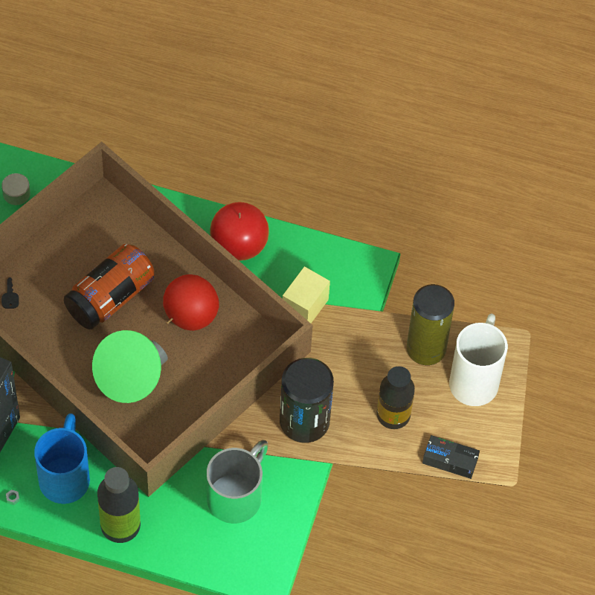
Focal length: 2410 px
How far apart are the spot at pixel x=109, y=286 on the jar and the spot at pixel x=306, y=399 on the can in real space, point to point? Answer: Around 0.33 metres.
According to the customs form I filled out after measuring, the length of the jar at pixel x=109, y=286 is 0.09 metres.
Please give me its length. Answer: 0.09 metres.
